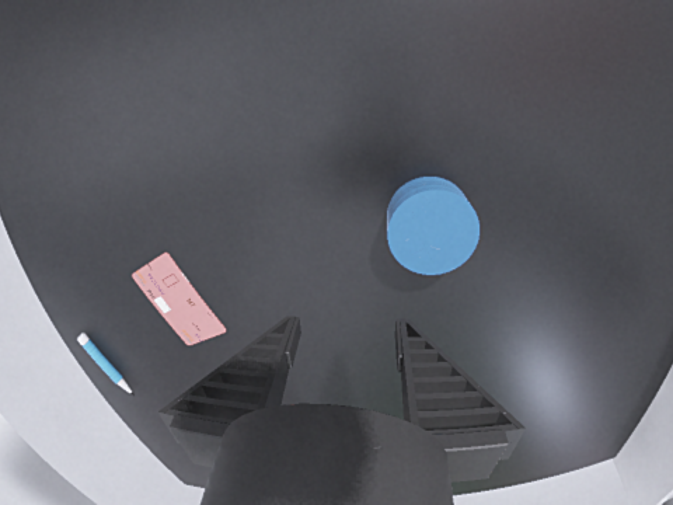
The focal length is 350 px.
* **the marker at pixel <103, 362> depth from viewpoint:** 33.4 centimetres
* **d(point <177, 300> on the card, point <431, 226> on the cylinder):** 21.9 centimetres
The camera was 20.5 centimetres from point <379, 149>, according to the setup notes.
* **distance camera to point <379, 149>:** 20.5 centimetres
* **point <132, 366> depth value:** 34.2 centimetres
